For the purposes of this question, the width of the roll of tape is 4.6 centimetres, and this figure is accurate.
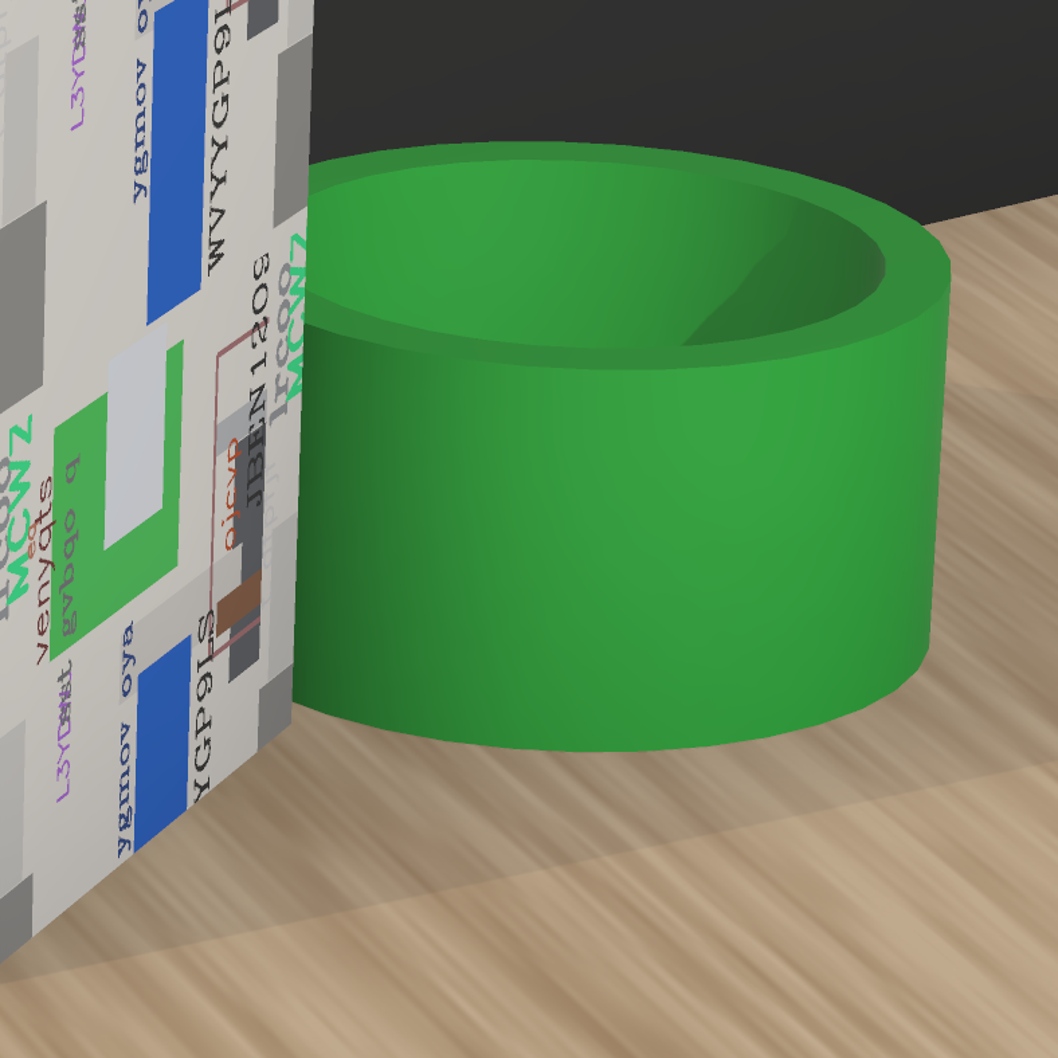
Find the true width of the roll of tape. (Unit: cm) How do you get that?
True size: about 4.6 cm (given)
No estimate is needed, so the answer is 4.6 cm.
